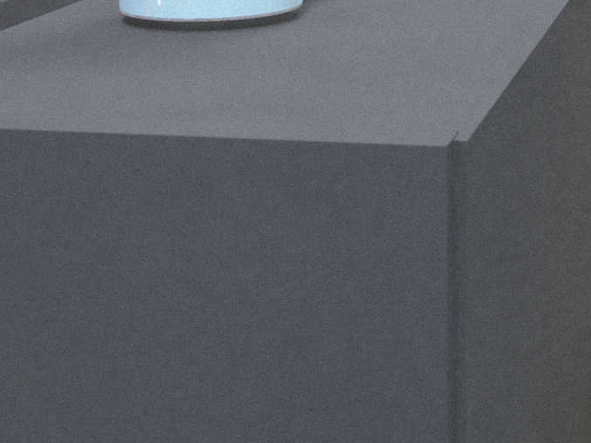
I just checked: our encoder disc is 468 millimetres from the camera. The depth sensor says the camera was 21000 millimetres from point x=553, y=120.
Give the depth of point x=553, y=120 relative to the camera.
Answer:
I think there's been a mix-up: it looks like 540 millimetres, not 21000 millimetres.
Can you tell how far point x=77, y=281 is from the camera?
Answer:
398 millimetres
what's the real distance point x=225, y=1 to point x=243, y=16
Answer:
8 millimetres
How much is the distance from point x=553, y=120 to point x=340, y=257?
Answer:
189 millimetres
